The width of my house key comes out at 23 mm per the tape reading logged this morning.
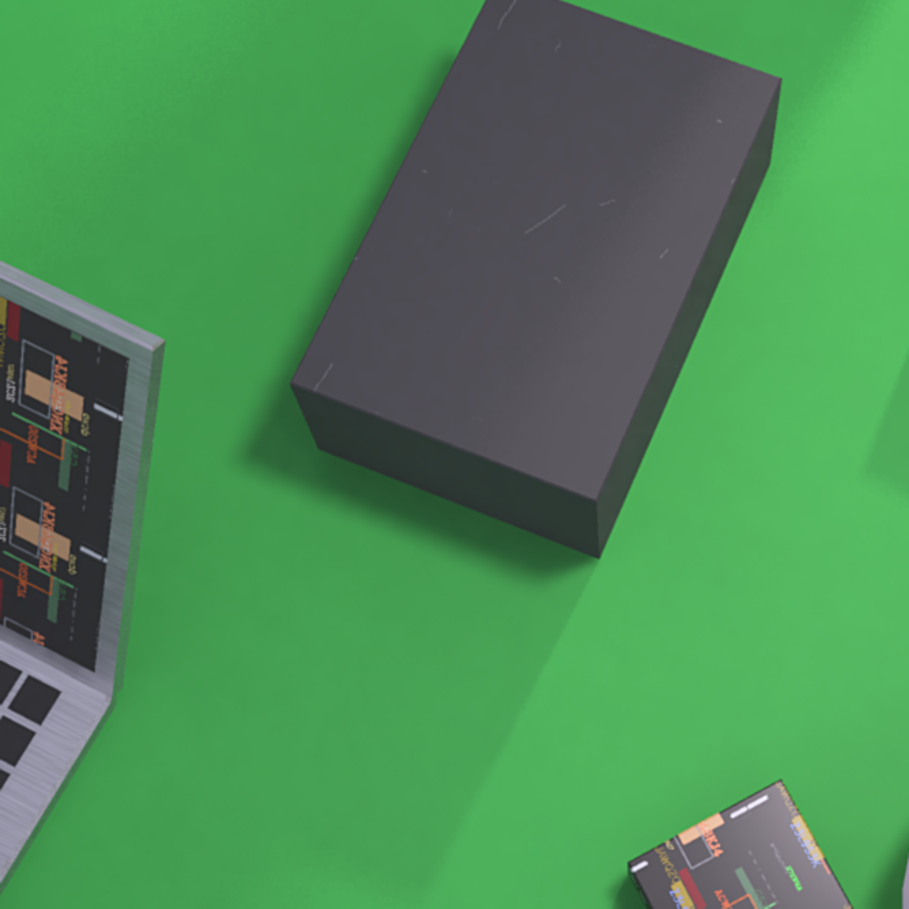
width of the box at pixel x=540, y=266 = 146 mm.
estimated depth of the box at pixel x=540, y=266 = 792 mm.
